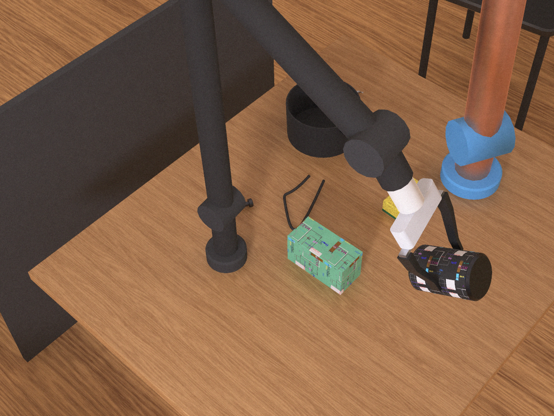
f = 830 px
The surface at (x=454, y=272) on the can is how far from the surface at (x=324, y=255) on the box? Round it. 0.4 m
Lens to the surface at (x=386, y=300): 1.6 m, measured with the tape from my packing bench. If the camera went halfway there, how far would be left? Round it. 0.8 m
